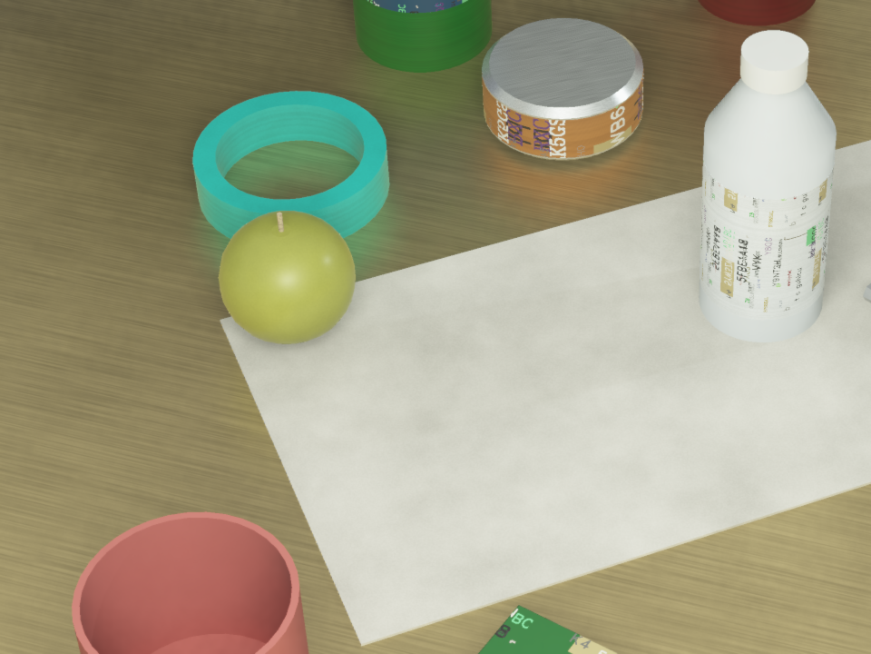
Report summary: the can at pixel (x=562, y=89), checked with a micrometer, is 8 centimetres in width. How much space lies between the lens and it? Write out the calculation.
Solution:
Real size ≈ 8.0 cm, as given
Endpoints: (483, 89), (642, 89)
Size in the image = 642 - 483 = 159 px
Focal length ≈ 2410 px
Depth = focal length × real size / size in the image = 2410 × 8.0 / 159 = 121.3 cm
